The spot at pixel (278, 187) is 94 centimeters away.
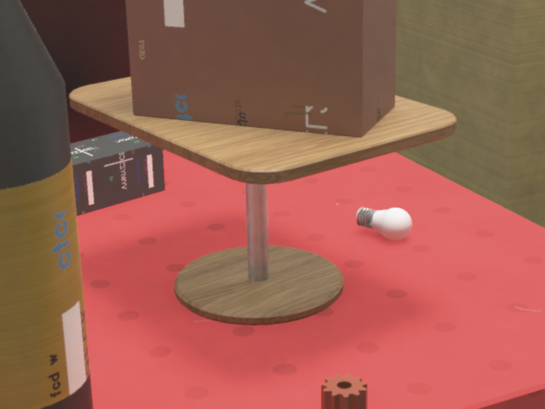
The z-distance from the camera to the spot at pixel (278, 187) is 94 centimeters.
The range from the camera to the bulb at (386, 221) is 82.2 centimeters.
